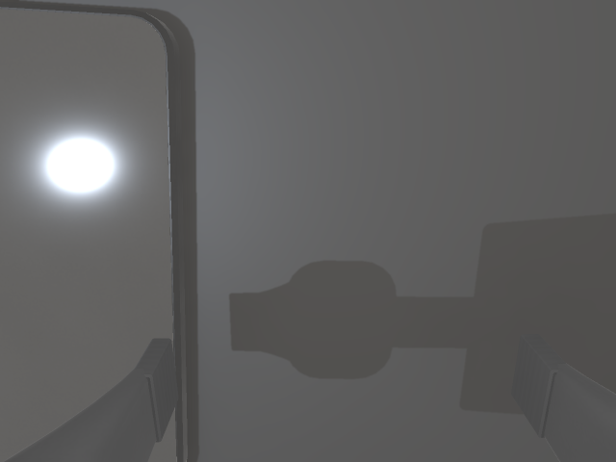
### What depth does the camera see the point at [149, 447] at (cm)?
10.9 cm

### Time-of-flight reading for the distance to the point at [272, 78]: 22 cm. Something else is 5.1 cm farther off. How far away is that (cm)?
27.1 cm

